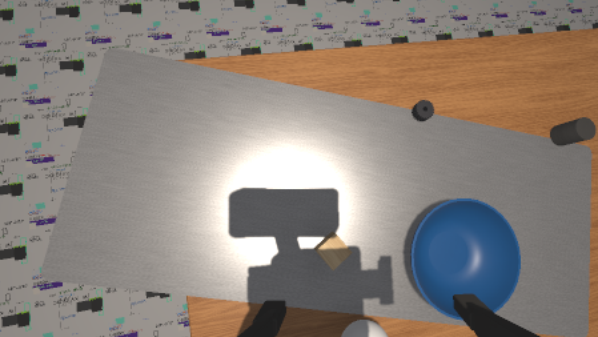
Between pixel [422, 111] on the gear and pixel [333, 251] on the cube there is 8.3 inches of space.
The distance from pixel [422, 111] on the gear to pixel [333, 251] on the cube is 8.3 inches.
